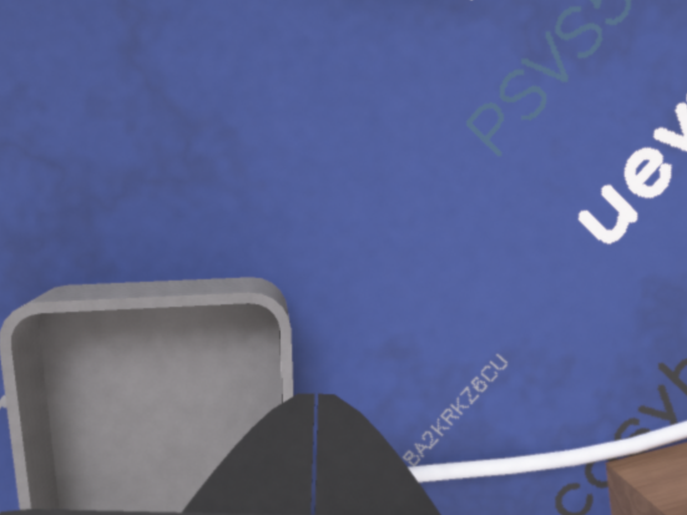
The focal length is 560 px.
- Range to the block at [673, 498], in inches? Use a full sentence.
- Seen from the camera, the block at [673, 498] lies at a depth of 8 inches.
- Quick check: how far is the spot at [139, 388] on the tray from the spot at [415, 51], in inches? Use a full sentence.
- Taking depth into account, the spot at [139, 388] on the tray and the spot at [415, 51] are 6 inches apart.
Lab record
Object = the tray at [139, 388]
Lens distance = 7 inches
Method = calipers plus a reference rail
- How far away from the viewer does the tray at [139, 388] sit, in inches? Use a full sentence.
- Relative to the camera, the tray at [139, 388] sits at a depth of 7 inches.
